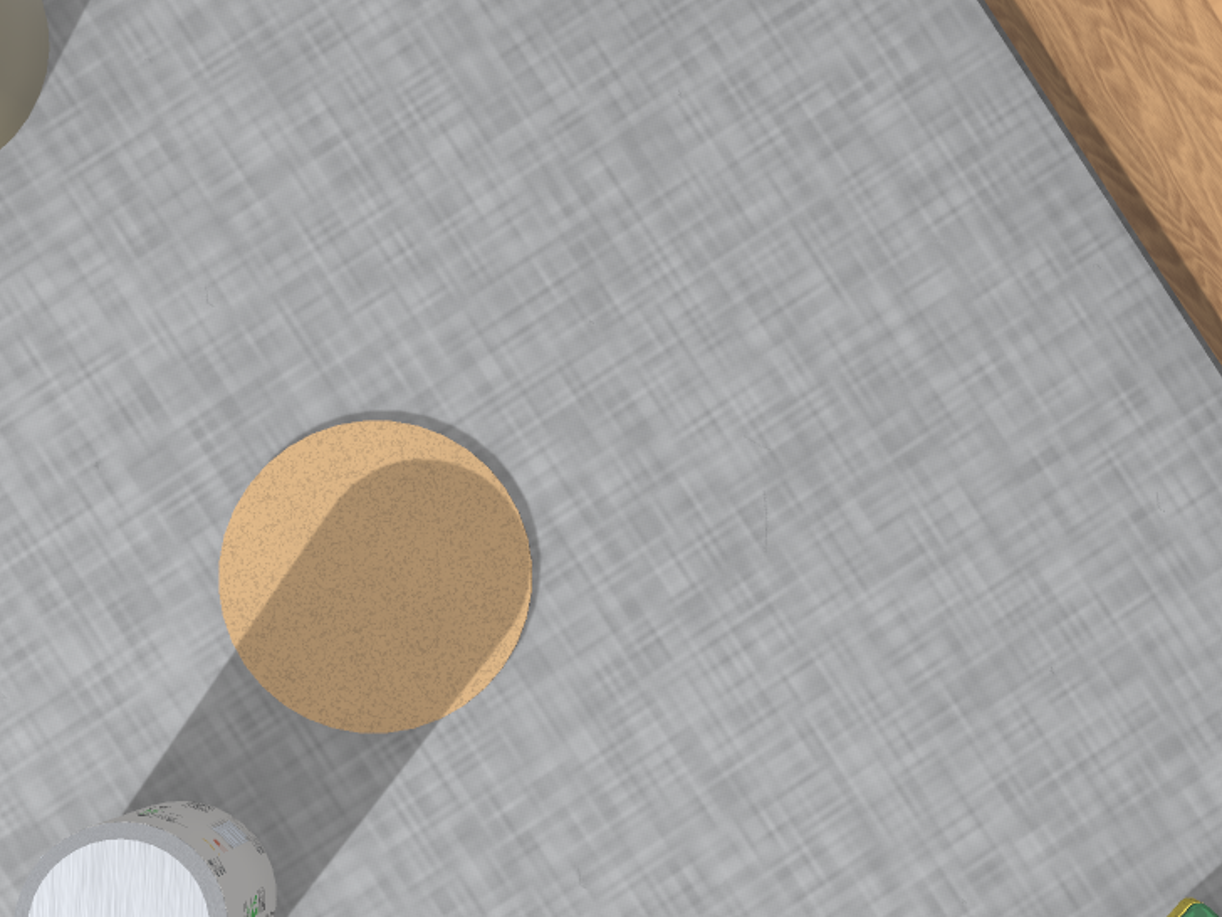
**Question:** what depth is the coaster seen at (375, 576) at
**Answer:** 1.25 meters.

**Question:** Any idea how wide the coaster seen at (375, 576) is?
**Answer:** 0.09 meters.

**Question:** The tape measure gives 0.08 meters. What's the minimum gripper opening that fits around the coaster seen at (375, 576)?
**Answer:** 0.08 meters.

